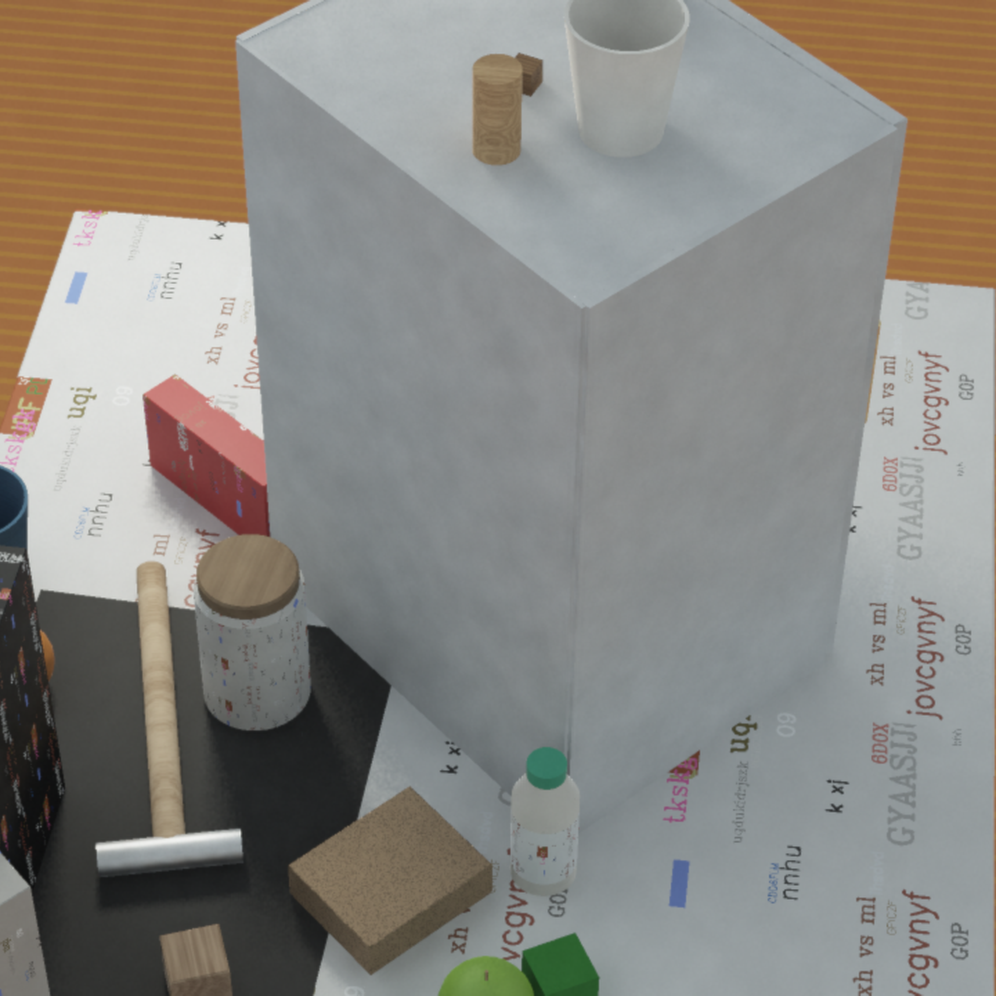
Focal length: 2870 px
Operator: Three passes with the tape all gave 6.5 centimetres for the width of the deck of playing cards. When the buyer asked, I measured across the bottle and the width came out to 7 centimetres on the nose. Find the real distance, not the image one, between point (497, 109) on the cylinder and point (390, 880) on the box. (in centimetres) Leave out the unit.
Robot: 84
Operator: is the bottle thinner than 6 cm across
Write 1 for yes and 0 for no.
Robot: 0
